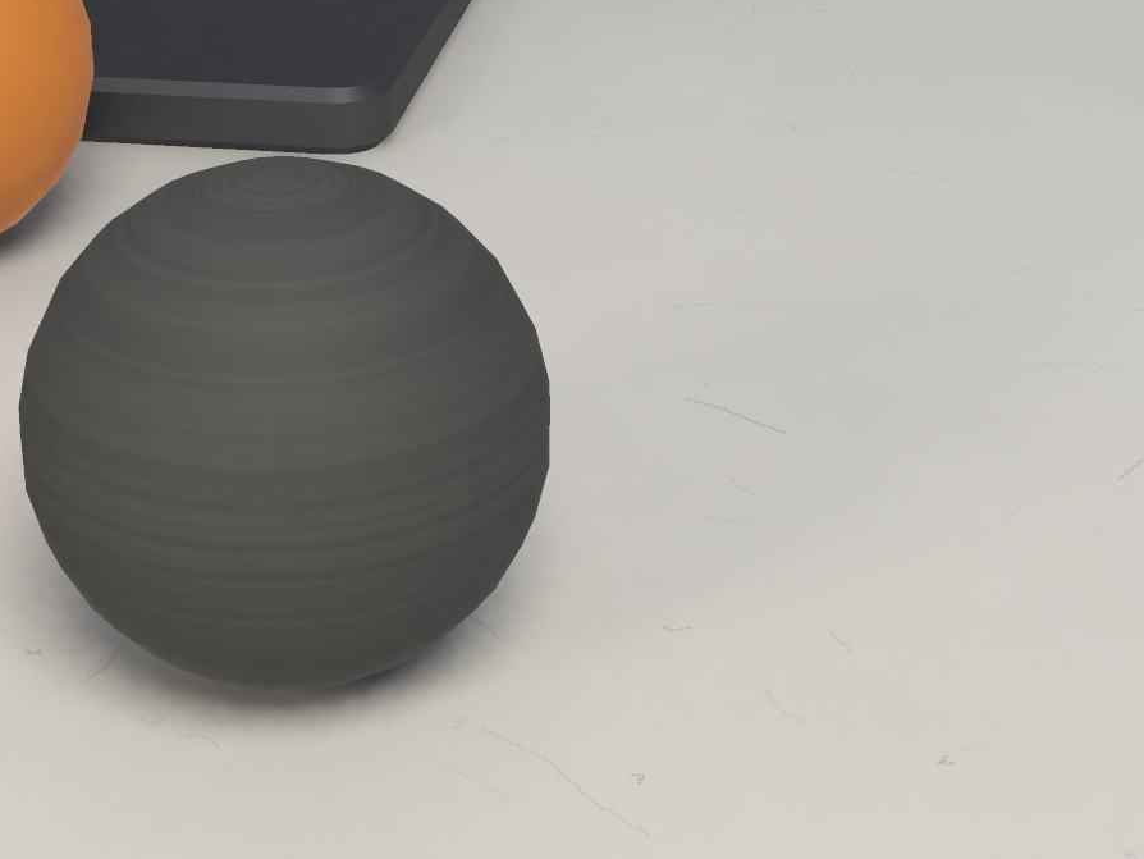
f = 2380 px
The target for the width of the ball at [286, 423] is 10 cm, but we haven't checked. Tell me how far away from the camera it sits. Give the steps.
True size ≈ 5.4 cm
Opposite edges: (19, 423), (549, 423)
Apparent size = 549 − 19 = 530 px
Depth = focal length × true size ÷ apparent size = 2380 × 5.4 ÷ 530 = 24.2 cm
